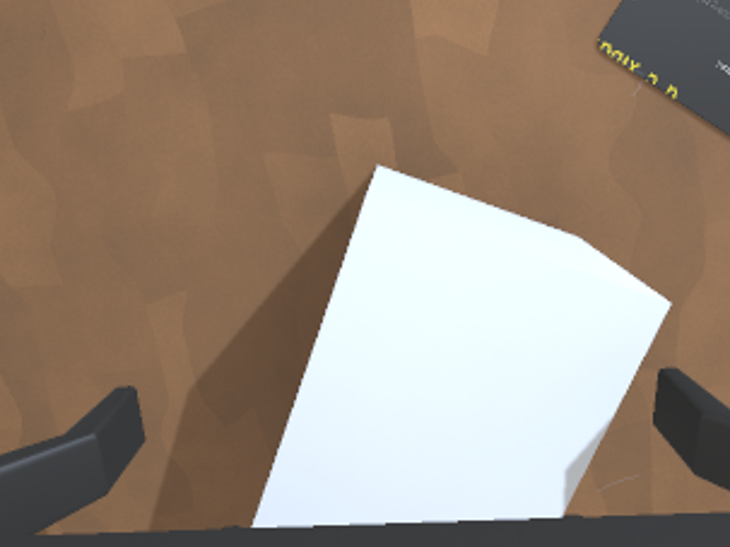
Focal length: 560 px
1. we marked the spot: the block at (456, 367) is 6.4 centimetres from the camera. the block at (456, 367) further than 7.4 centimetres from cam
nope
